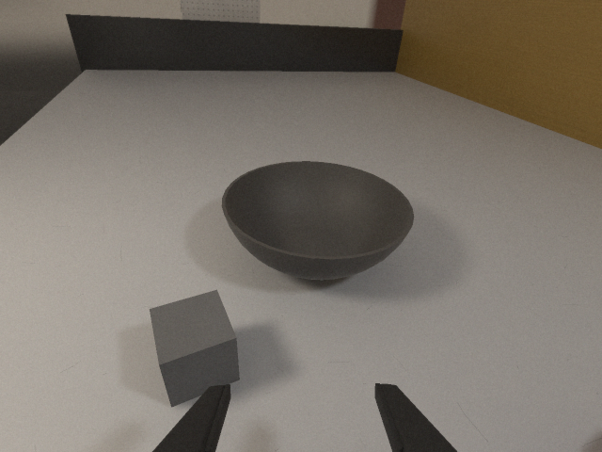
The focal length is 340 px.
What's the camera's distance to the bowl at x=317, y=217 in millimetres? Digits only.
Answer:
384
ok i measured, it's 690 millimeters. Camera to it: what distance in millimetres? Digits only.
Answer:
690
